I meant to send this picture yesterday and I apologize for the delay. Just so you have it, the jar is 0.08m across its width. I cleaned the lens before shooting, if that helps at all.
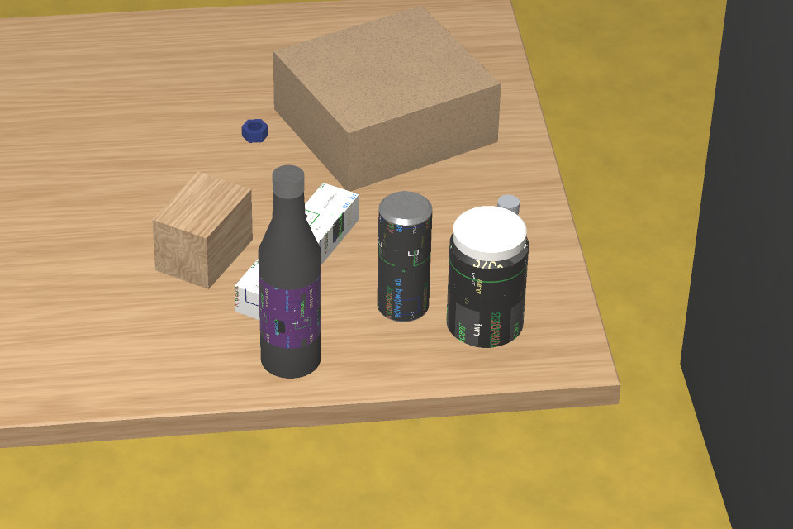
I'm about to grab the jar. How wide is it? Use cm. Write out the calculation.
Actual size = 8.0 cm, as given
No estimate is needed, so the answer is 8.0 cm.
